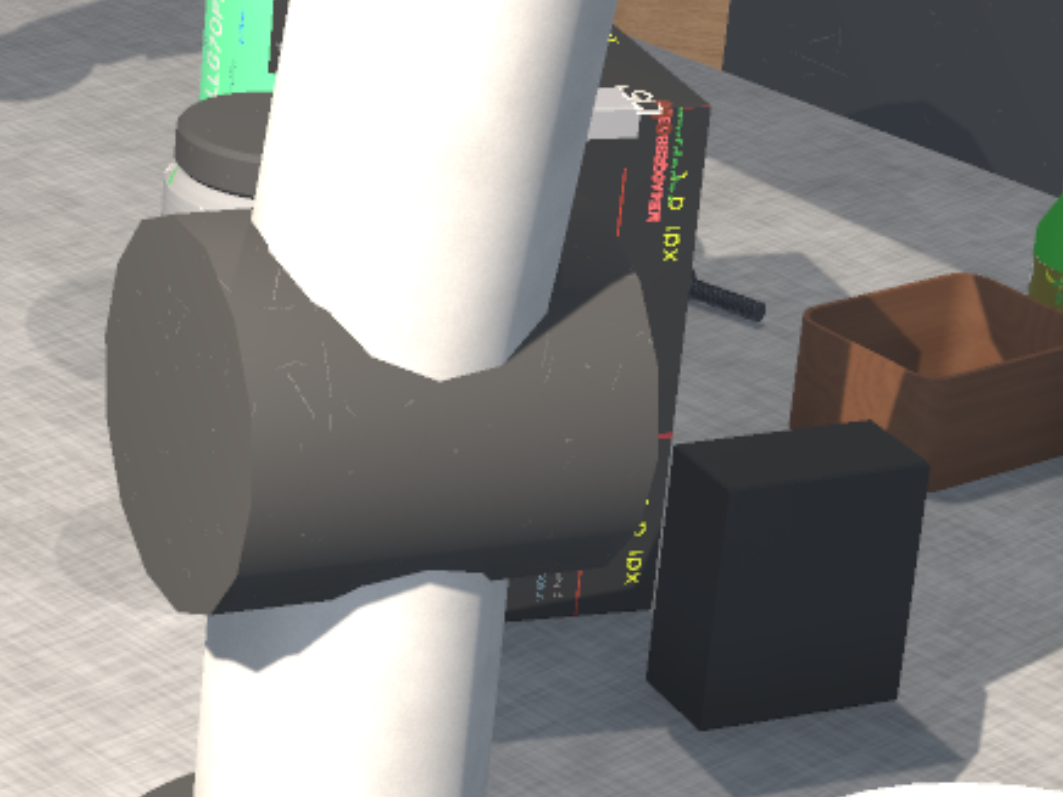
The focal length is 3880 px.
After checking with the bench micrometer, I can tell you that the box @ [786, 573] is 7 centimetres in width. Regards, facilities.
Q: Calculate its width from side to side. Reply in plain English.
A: 7 centimetres wide.
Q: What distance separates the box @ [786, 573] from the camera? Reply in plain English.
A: The camera is 104.7 centimetres from the box @ [786, 573].
